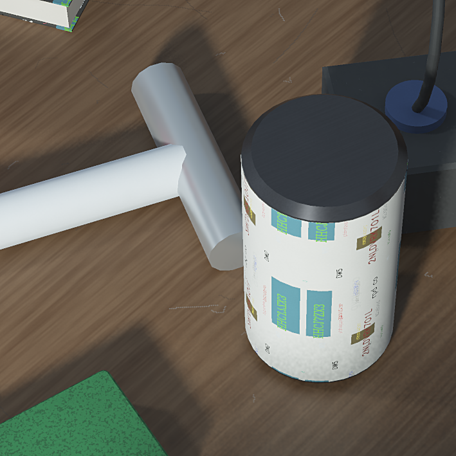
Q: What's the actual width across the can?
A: 2.5 inches
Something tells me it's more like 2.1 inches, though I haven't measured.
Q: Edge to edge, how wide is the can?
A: 2.5 inches
